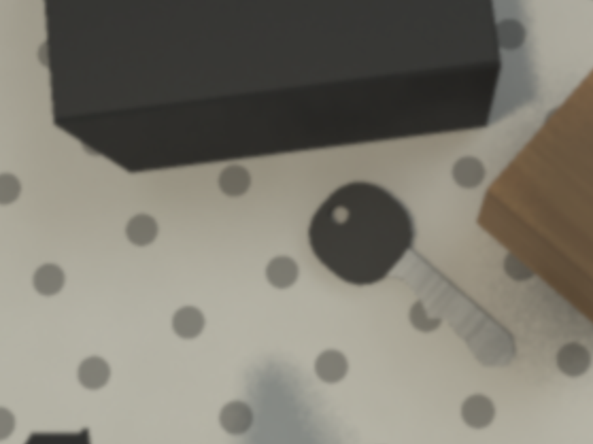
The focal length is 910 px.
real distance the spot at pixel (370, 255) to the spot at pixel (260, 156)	3.2 centimeters
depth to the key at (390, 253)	18.6 centimeters
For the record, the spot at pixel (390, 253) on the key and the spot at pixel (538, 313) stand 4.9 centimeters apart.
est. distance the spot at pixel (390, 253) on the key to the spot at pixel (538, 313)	4.9 centimeters
